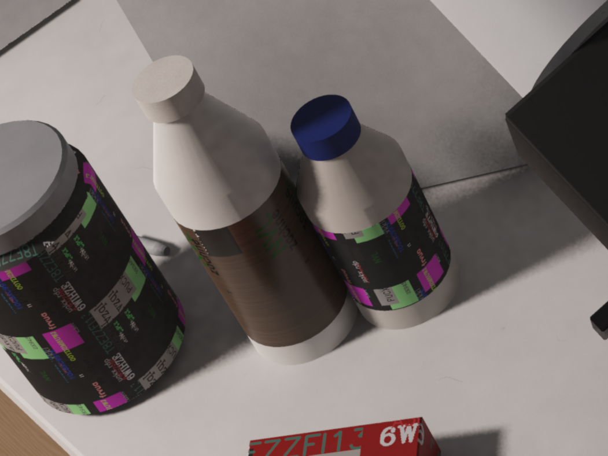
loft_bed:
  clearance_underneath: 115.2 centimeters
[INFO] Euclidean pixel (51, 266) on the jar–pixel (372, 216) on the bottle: 15.4 centimeters
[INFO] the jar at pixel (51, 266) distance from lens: 87.6 centimeters
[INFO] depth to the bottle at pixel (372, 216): 85.9 centimeters
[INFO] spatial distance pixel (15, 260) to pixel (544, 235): 26 centimeters
